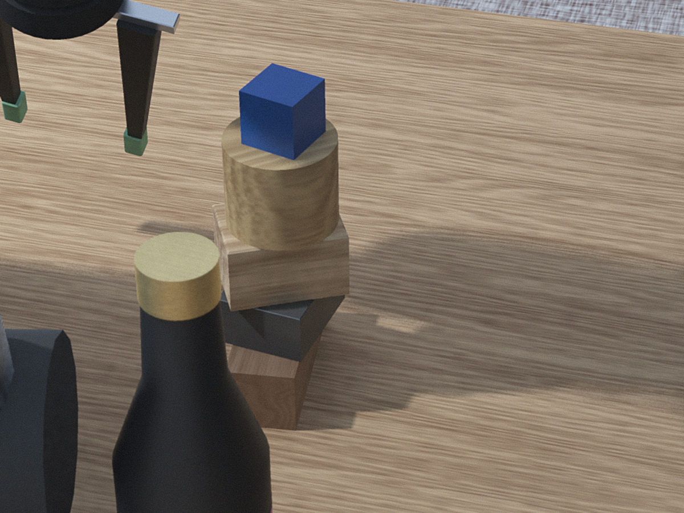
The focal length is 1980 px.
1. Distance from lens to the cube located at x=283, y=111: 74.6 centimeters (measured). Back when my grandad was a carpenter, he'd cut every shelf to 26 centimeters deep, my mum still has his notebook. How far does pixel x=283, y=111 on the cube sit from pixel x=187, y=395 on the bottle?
~18.3 centimeters.
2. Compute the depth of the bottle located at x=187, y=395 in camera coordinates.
~59.2 centimeters.
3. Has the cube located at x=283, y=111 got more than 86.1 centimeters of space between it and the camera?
No.
